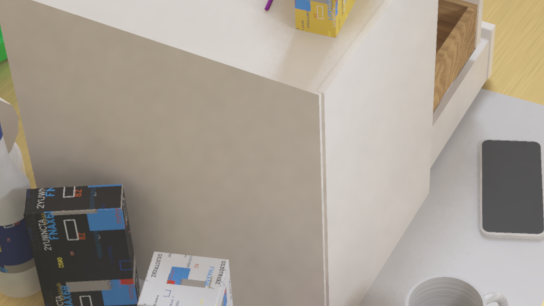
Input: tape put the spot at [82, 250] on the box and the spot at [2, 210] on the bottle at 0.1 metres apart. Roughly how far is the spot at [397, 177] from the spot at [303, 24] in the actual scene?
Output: 0.31 metres
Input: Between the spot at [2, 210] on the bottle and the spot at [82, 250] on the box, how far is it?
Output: 0.1 metres
